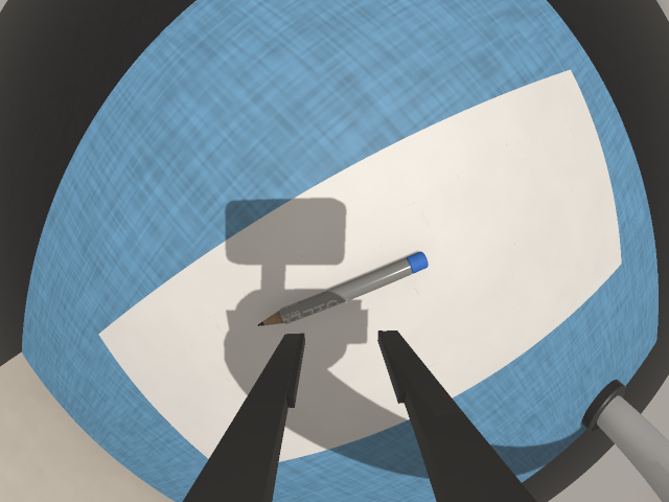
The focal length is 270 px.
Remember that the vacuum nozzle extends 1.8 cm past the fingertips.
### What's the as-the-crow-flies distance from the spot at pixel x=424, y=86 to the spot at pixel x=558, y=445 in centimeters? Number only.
51

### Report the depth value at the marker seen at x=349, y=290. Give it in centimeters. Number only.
16.2

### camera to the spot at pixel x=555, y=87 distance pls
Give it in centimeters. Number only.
14

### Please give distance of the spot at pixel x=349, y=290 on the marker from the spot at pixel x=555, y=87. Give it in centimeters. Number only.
23.5

